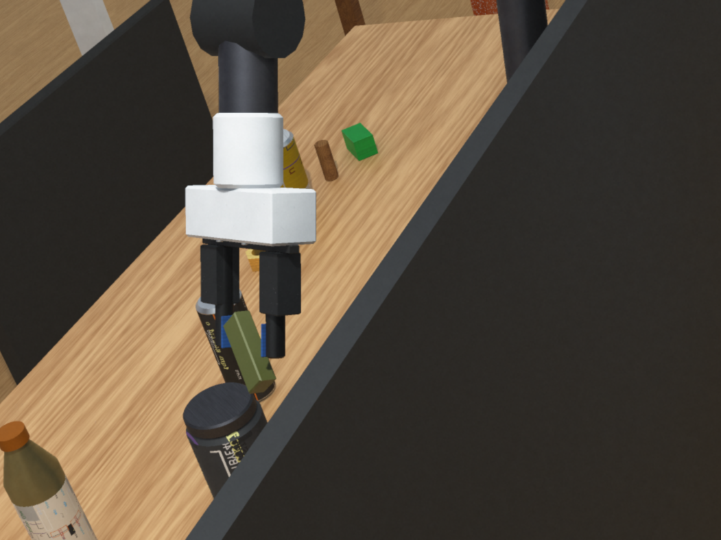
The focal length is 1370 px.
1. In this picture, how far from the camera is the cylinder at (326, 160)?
77 in.
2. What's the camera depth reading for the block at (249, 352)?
40.4 in.
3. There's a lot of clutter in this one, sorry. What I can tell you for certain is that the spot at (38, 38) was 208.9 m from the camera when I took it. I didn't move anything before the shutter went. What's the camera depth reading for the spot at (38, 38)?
Roughly 208.9 in. The 208.9 m figure must have the wrong number or unit.
